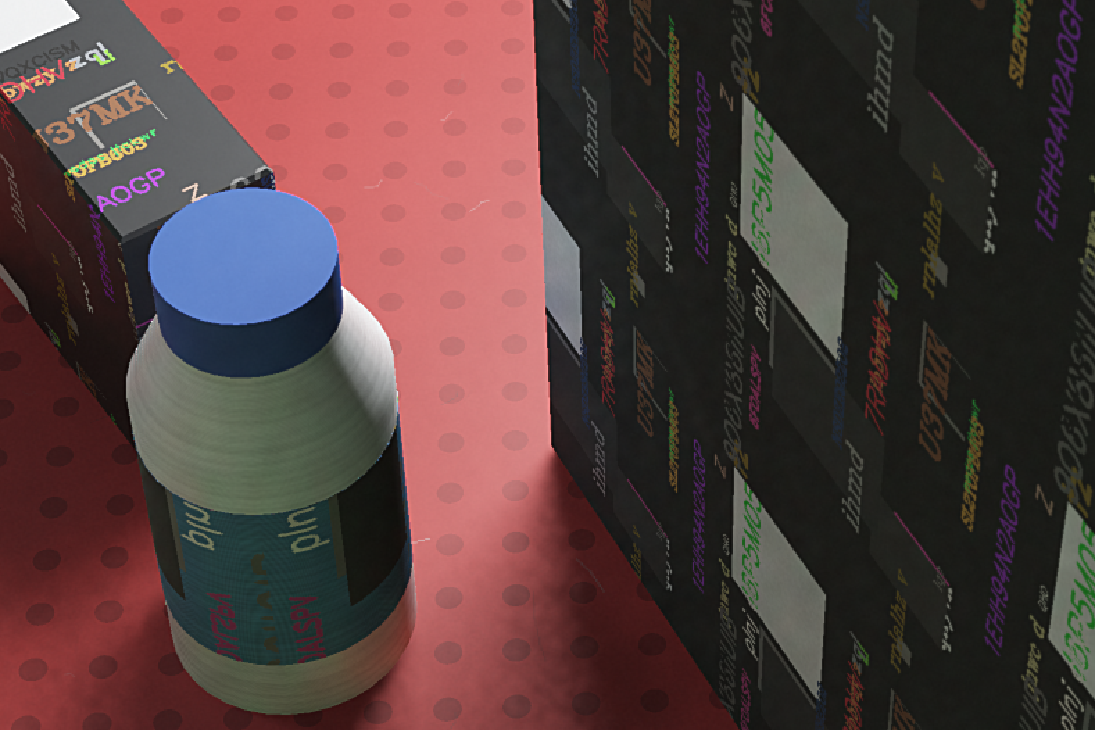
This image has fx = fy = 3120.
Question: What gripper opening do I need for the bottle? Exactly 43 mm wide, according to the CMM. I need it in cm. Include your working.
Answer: Physical size ≈ 4.3 cm (as stated)
So the width is 4.3 cm.
